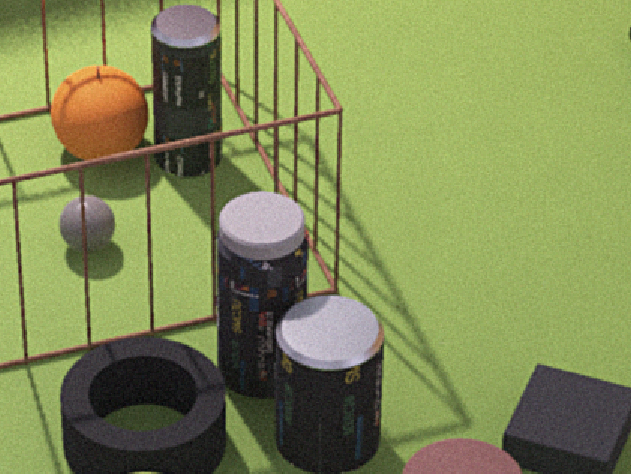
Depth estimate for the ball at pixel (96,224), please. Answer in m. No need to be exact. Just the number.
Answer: 2.2
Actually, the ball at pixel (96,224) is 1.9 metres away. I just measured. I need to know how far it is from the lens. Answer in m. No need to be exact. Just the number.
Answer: 1.9
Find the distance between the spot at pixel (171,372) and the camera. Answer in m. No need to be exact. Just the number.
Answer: 1.8
